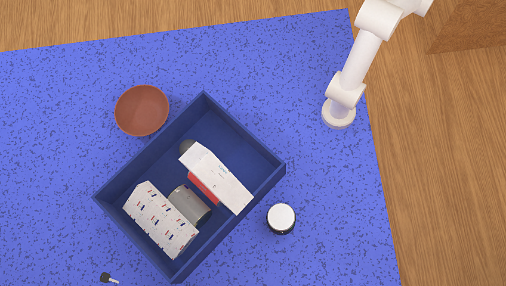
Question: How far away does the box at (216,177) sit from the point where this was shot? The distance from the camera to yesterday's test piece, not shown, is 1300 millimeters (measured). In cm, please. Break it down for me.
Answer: Real span ~ 6.4 cm
Edges: (207, 187), (227, 168)
Apparent span = sqrt((227 - 207)**2 + (187 - 168)**2) = 28 px
Focal length ~ 430 px
Distance from the camera = focal length * real span / apparent span = 430 * 6.4 / 28 = 98.3 cm
